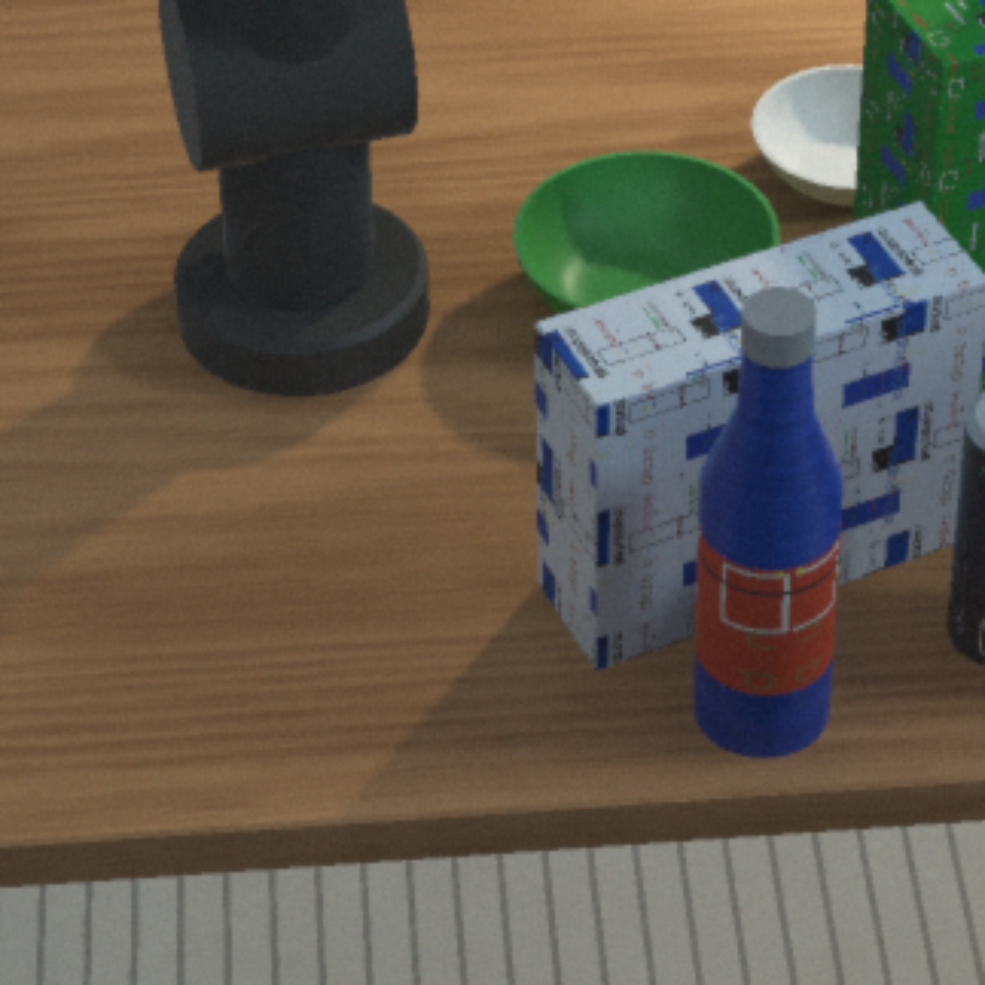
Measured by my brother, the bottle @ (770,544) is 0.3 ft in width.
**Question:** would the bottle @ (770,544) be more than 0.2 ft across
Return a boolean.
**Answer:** true

